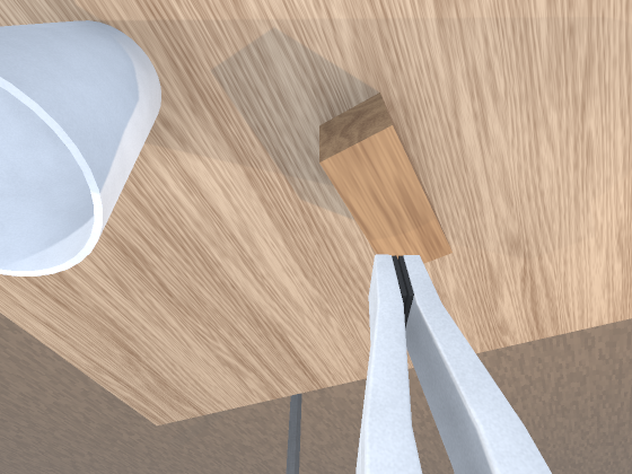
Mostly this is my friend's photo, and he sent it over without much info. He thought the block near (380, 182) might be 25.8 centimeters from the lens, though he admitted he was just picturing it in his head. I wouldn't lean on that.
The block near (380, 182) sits 19.9 centimeters from the camera.
